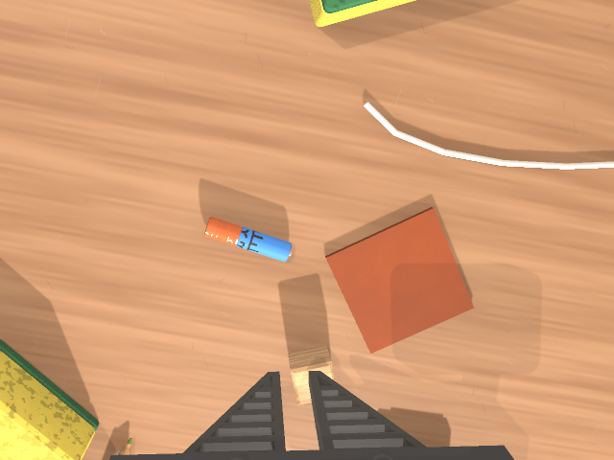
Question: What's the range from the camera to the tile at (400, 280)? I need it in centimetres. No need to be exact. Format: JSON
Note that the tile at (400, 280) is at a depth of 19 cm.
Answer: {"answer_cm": 19}

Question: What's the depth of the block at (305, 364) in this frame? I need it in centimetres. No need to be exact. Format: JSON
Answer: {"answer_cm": 18}

